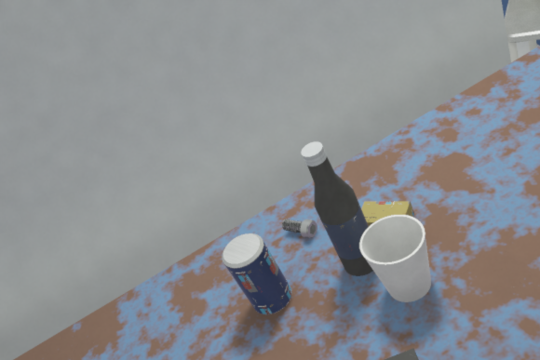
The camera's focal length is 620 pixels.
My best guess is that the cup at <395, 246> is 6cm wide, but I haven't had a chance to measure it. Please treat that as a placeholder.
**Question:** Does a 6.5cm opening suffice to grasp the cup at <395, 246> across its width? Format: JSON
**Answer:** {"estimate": false}

